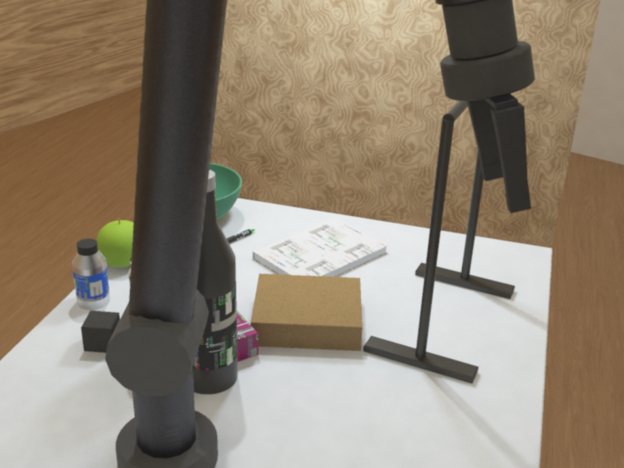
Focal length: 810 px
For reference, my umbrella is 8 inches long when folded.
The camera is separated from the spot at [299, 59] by 63.9 inches.
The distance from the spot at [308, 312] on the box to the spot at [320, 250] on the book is 9 inches.
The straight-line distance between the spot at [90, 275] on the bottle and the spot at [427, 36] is 30.5 inches.
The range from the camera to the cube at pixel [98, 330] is 43.8 inches.
